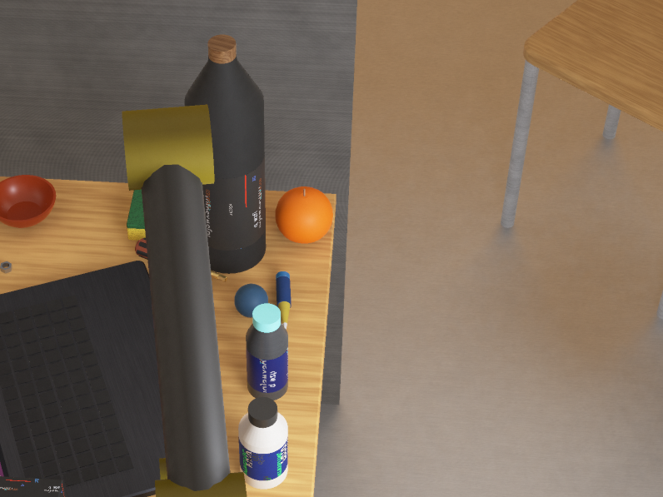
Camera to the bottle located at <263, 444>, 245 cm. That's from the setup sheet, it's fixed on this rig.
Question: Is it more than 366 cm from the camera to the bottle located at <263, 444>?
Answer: no

